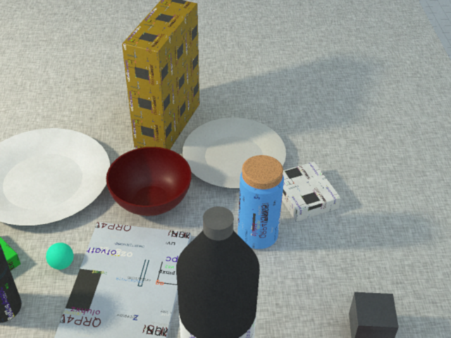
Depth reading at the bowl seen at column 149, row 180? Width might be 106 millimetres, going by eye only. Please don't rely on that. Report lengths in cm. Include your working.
Actual span ≈ 13.4 cm
Opposite edges: (106, 181), (190, 181)
Apparent span = 190 − 106 = 84 px
Focal length ≈ 640 px
Depth = focal length × actual span / apparent span = 640 × 13.4 / 84 = 102.1 cm
